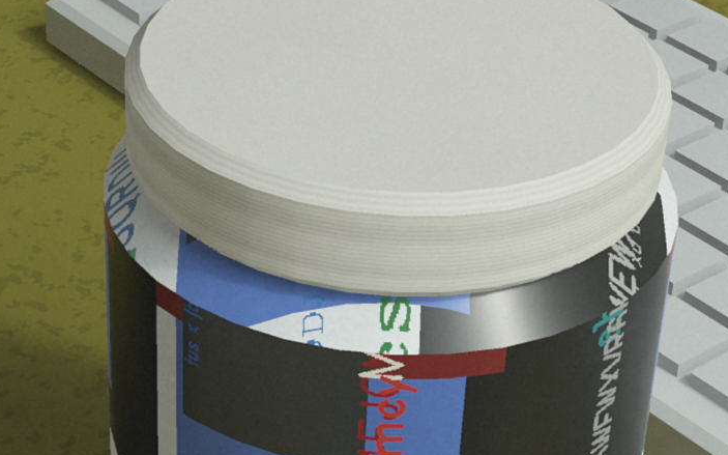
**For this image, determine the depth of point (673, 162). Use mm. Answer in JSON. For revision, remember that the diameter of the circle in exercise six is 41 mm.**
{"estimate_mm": 449}

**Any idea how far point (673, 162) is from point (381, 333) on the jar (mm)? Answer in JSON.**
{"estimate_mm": 203}

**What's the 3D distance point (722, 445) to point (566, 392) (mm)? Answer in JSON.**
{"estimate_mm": 112}

